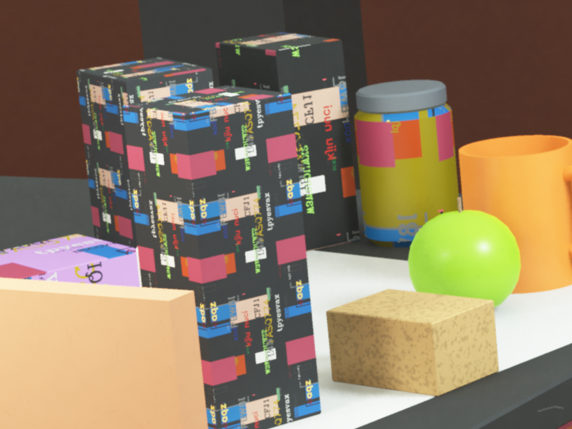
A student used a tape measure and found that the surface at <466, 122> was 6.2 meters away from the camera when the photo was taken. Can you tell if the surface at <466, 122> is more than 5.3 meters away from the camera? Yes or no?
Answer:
yes
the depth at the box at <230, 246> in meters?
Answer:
1.9 meters from the camera.
